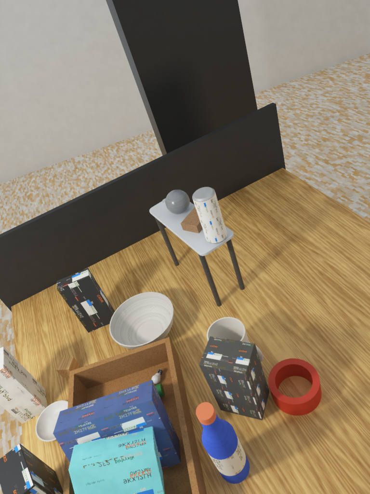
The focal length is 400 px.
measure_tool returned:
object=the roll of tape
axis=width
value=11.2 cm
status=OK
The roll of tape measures 11.2 cm across.
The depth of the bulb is 107.7 cm.
